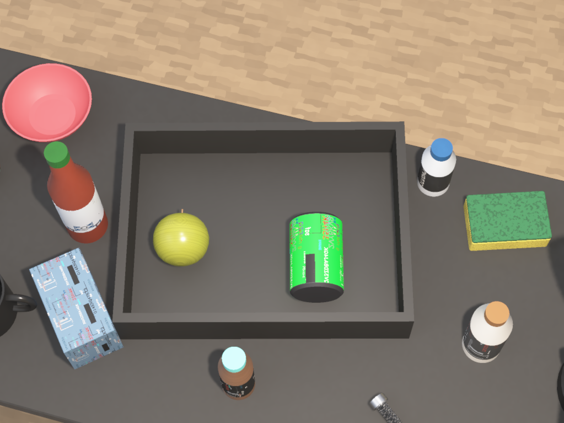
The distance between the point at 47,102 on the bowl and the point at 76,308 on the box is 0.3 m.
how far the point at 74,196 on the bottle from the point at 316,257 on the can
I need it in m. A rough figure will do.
0.3
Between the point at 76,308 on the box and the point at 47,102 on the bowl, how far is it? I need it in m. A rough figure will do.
0.3
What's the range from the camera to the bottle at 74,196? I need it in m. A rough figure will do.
1.2
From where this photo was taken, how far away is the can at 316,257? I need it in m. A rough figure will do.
1.2
